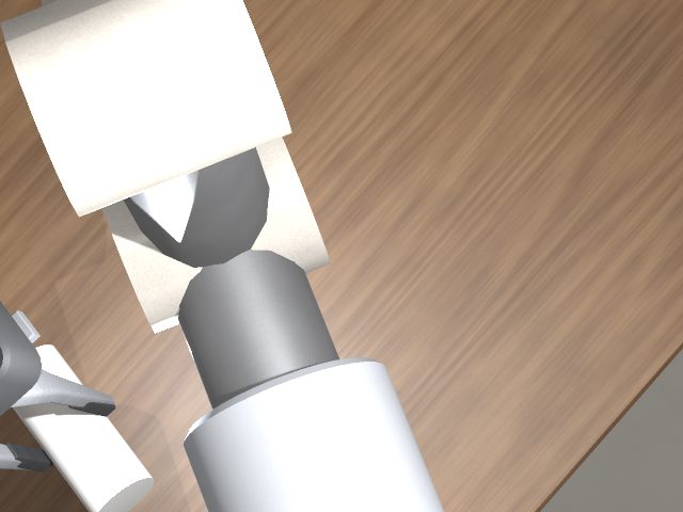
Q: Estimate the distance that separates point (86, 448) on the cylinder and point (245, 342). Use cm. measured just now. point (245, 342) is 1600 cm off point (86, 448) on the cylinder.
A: 1600 cm can't be right. It looks like about 24.5 cm.
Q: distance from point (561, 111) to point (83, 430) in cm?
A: 29.7 cm
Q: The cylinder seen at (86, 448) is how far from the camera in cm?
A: 106.9 cm
